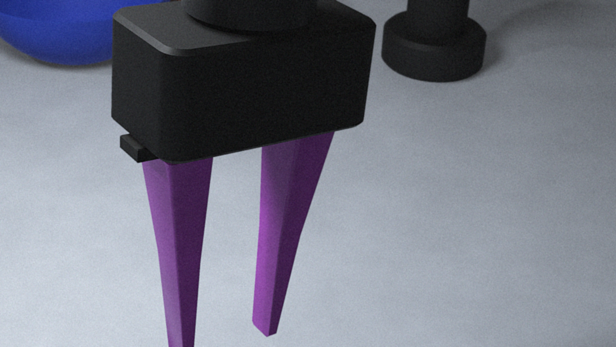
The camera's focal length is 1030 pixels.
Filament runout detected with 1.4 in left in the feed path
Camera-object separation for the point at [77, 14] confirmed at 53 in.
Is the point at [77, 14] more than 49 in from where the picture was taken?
yep
